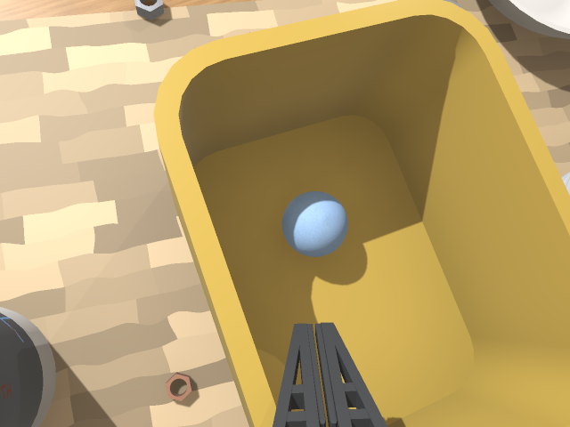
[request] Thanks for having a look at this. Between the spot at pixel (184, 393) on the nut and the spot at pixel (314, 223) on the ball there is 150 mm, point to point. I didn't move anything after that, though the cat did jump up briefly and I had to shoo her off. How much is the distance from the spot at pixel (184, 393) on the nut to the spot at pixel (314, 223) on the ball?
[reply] 150 mm.
